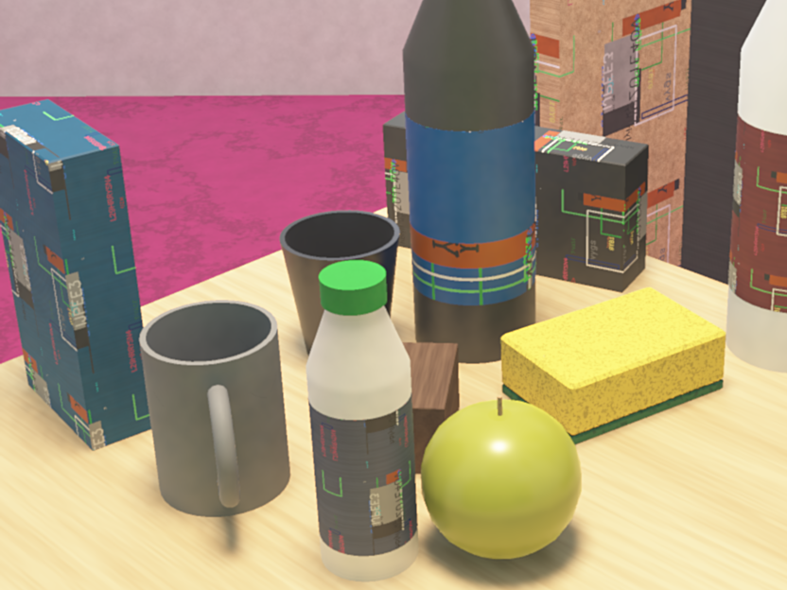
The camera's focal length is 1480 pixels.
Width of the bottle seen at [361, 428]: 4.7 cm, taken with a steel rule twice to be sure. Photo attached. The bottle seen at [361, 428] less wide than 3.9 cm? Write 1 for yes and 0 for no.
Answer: 0
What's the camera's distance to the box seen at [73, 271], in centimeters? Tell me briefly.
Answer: 77.2 cm from the camera.
